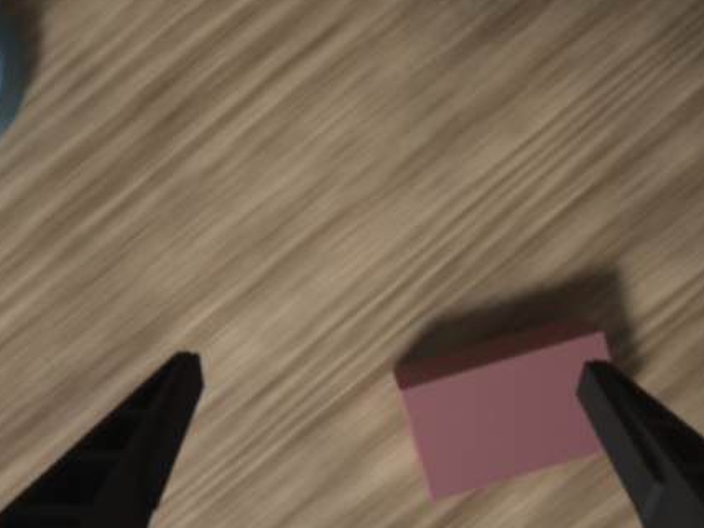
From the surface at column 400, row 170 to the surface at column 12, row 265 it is 19.5 centimetres.
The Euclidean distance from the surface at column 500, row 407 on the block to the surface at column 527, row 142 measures 12.9 centimetres.
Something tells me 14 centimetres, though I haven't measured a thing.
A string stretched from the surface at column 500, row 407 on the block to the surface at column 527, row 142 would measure 12.9 centimetres.
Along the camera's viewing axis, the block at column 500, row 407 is 23.9 centimetres out.
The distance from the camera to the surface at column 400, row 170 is 25.5 centimetres.
